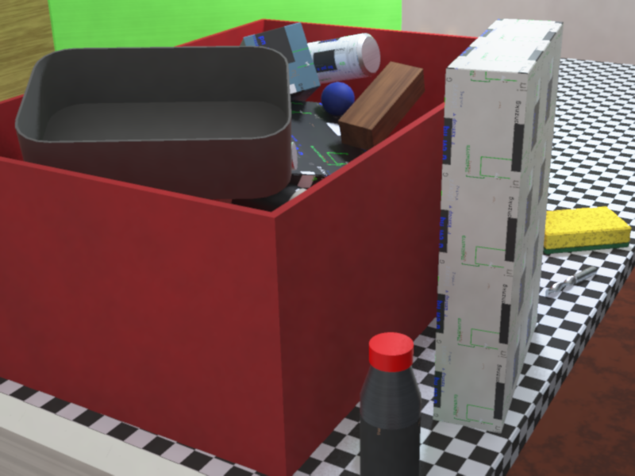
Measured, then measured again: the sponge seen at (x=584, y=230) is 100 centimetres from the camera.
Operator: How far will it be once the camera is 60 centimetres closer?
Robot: It works out to 40 centimetres.
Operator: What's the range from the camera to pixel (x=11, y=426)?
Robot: That's 41.1 centimetres.
